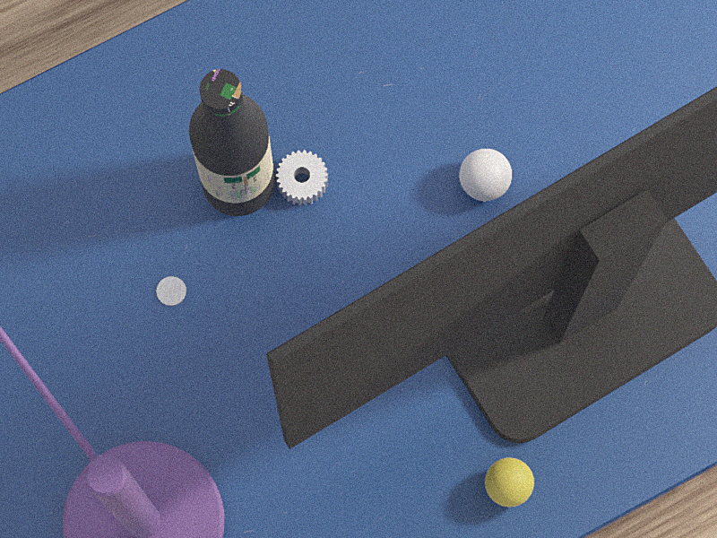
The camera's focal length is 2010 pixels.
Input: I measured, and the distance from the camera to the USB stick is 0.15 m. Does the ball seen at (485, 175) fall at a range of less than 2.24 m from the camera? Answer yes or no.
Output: Yes.
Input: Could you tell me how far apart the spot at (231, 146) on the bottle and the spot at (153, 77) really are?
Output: 0.21 m.
